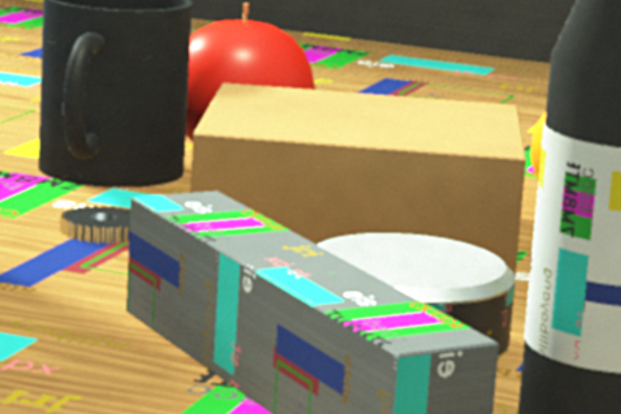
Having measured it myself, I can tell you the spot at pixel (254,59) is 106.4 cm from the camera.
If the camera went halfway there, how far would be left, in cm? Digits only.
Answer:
53.2
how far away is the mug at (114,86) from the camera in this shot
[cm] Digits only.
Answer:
101
